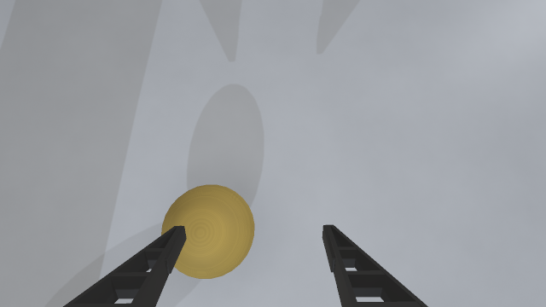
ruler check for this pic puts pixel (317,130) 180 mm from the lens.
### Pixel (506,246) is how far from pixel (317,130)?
Taking depth into account, pixel (317,130) and pixel (506,246) are 146 mm apart.

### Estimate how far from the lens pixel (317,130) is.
Pixel (317,130) sits 180 mm from the camera.

